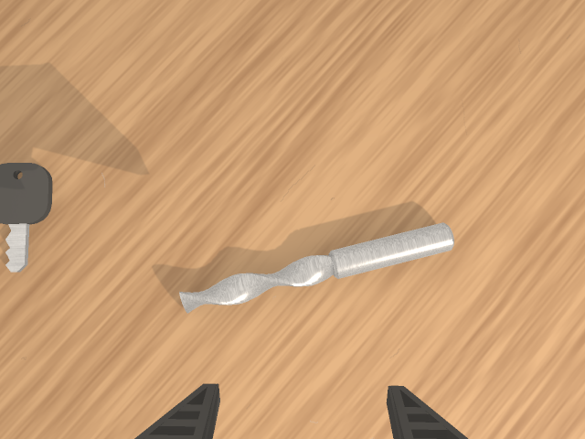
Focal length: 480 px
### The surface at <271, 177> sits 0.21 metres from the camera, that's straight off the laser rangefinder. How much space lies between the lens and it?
0.21 metres, going by the figure you gave.

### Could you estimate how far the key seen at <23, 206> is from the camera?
Depth: 0.202 metres.

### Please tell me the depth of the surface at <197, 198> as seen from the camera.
0.208 metres from the camera.

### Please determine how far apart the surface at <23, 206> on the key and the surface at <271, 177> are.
0.105 metres

